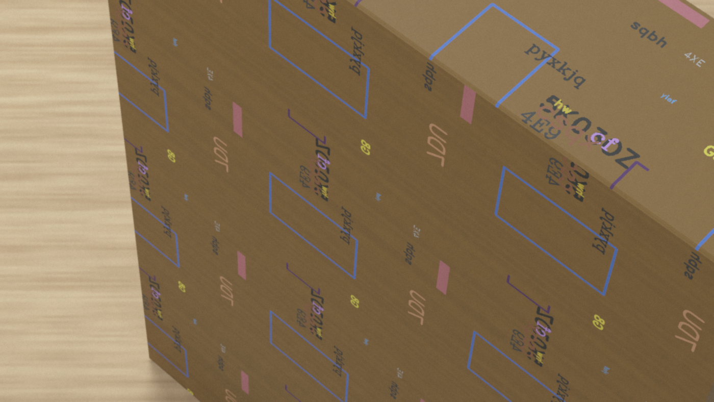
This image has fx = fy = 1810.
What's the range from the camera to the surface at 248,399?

The camera is separated from the surface at 248,399 by 645 mm.

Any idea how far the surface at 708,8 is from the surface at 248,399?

The distance from the surface at 708,8 to the surface at 248,399 is 297 mm.

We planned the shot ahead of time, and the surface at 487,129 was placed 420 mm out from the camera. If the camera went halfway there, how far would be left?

That comes to 210 mm.

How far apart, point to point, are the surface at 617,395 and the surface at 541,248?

The Euclidean distance from the surface at 617,395 to the surface at 541,248 measures 47 mm.

